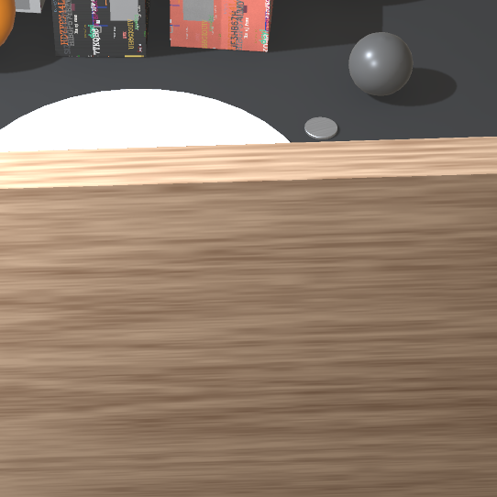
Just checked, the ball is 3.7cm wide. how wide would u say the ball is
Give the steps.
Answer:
Actual size = 3.7 cm (your figure)
Answer: 3.7 cm
